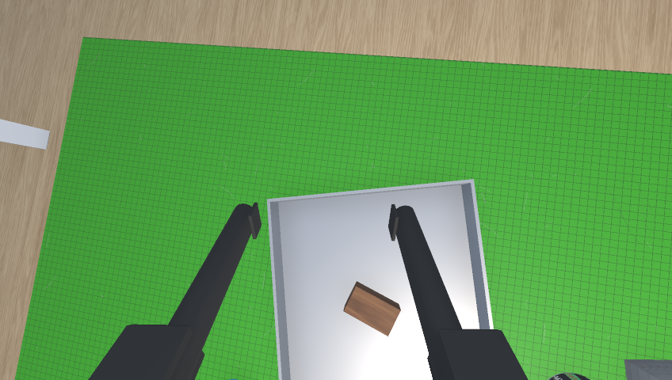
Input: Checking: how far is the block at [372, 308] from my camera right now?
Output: That's 328 mm.
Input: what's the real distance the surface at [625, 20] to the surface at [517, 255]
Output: Around 1261 mm, point to point.
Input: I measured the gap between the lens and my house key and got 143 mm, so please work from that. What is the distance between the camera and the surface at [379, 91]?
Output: About 372 mm.
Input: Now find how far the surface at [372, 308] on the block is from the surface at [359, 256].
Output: It's about 66 mm.
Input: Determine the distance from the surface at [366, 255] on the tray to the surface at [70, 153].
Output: About 513 mm, straight-line.
